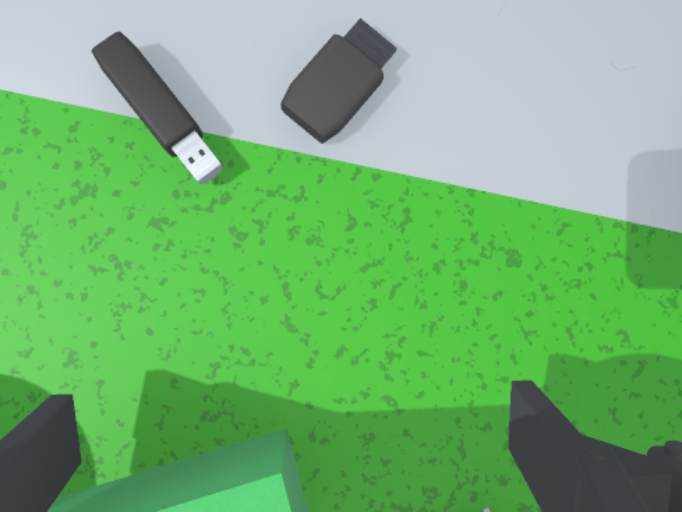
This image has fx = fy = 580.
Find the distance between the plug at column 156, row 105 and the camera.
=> around 6.2 inches
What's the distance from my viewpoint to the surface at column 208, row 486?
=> around 5.1 inches
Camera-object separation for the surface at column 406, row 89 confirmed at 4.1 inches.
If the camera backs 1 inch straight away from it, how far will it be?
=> 5.1 inches
